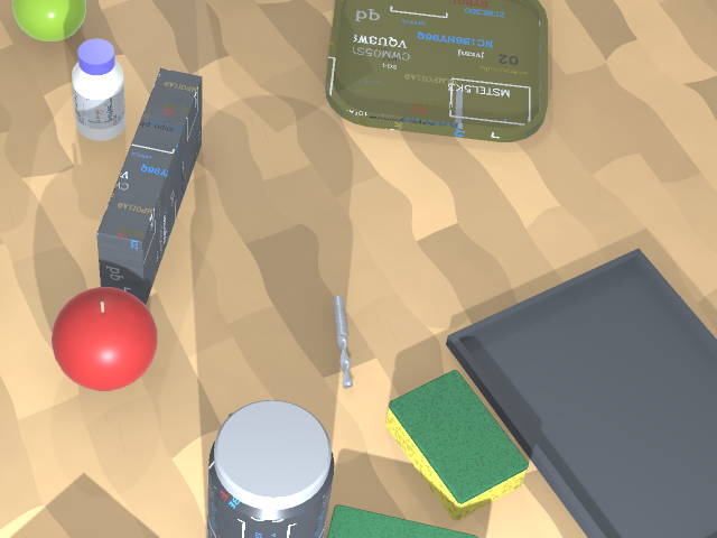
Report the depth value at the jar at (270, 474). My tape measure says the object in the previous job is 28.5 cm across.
97.6 cm
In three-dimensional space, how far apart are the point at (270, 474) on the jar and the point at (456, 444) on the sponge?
19.8 cm
